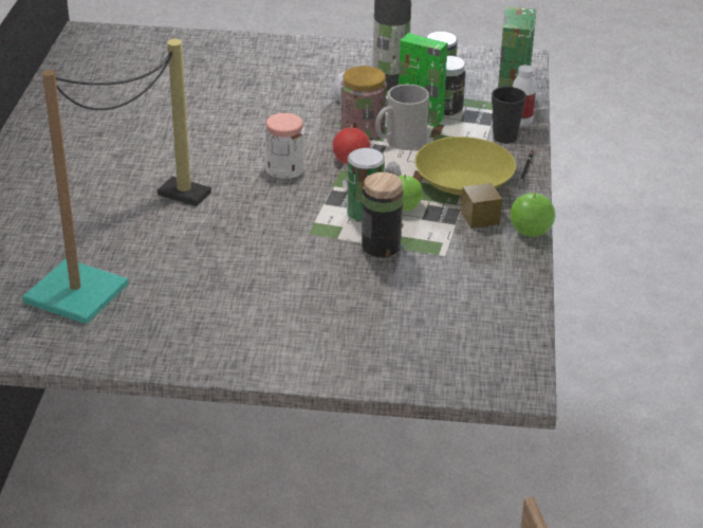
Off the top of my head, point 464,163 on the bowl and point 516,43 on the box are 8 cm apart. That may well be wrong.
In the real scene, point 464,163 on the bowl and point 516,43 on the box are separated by 29 cm, point to point.
